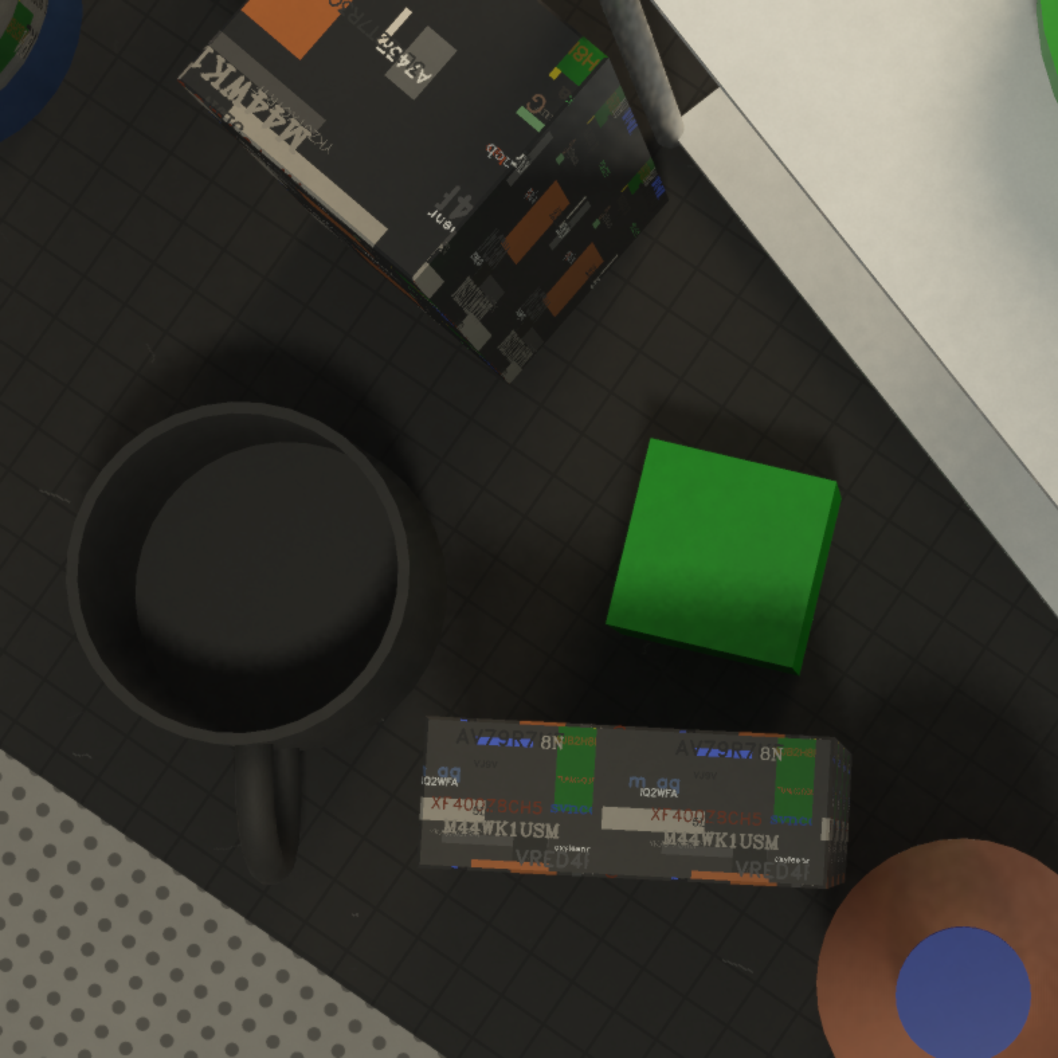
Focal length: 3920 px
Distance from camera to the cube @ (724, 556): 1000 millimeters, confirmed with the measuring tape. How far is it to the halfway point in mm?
500 millimeters.
